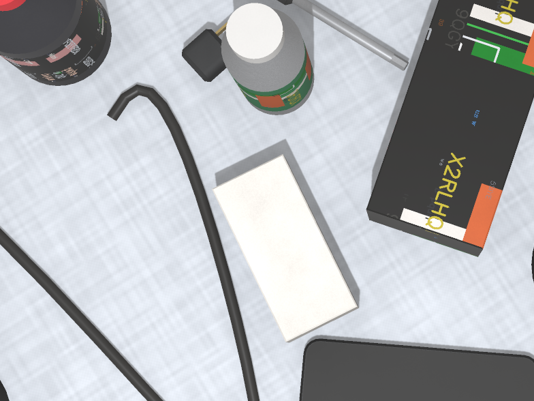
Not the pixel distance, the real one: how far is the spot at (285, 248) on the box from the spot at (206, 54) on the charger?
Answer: 12.9 centimetres.
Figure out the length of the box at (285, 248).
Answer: 10.2 centimetres.
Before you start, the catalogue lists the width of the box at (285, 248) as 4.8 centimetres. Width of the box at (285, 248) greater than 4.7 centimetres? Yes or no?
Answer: Yes.
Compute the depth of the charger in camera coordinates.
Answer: 98.1 centimetres.
